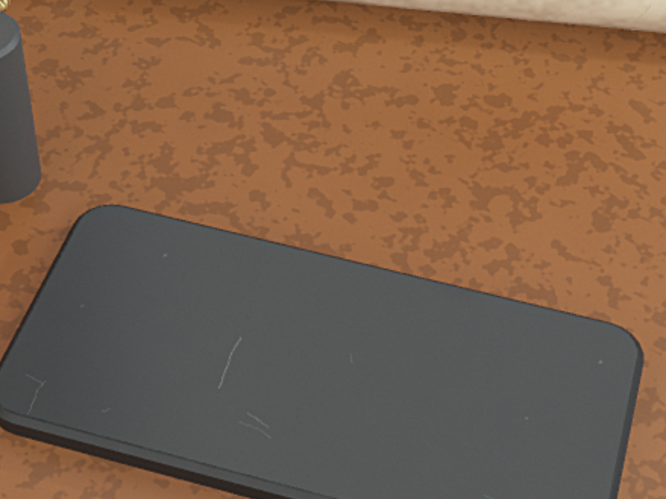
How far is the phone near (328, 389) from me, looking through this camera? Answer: 39.5cm
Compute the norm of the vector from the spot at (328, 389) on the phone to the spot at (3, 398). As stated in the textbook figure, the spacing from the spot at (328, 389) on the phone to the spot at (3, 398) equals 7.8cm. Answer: 7.8cm
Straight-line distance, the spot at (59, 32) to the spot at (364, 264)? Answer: 13.2cm
